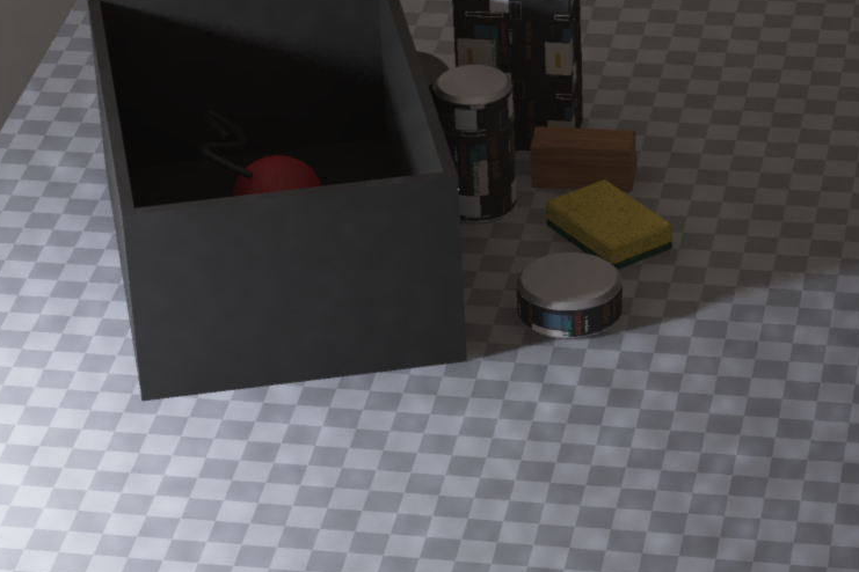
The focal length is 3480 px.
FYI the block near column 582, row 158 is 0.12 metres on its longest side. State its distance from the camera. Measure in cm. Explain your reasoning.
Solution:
True size ≈ 12.0 cm, as given
Opposite edges: (531, 157), (635, 160)
Size in the image = √((635 - 531)² + (160 - 157)²) = 104 px
Depth = focal length × true size / size in the image = 3480 × 12.0 / 104 = 401.5 cm
